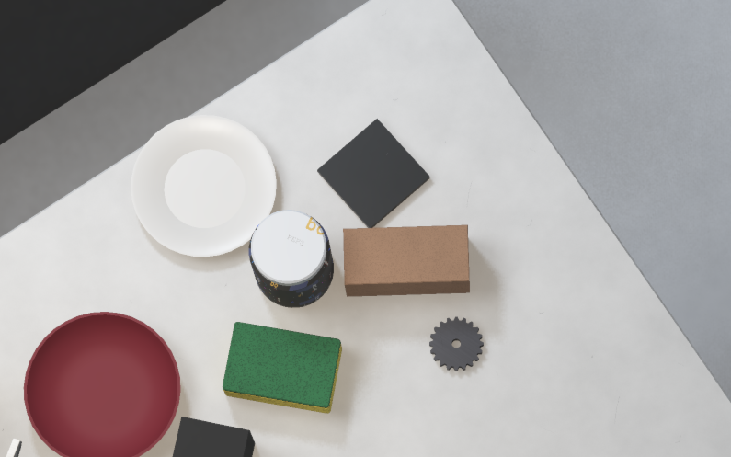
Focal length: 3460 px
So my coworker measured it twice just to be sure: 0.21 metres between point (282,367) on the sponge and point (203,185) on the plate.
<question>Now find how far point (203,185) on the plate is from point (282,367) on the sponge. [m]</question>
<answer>0.21 metres.</answer>
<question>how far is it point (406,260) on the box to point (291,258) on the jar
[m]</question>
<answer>Roughly 0.12 metres.</answer>
